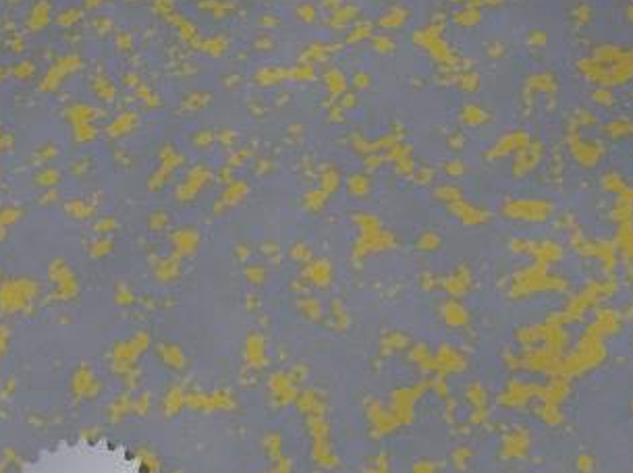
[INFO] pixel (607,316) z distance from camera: 22 cm
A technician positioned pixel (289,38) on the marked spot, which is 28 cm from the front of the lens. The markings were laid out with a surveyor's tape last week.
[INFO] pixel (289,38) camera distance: 28 cm
